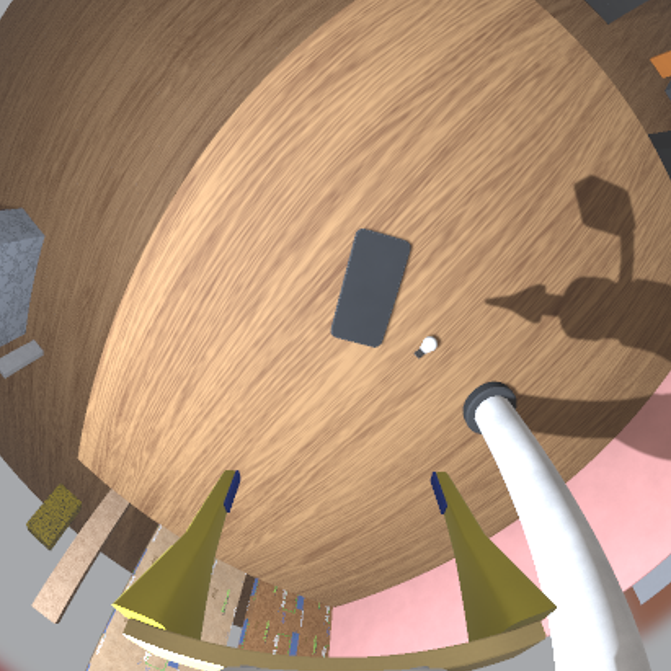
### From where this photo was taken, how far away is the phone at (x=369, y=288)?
approx. 38.6 cm

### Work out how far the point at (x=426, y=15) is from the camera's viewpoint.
approx. 24.8 cm

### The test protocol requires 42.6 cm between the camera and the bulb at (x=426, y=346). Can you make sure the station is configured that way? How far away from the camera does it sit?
approx. 39.6 cm

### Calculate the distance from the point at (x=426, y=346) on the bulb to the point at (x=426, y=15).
approx. 49 cm

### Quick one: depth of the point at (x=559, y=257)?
approx. 35.5 cm

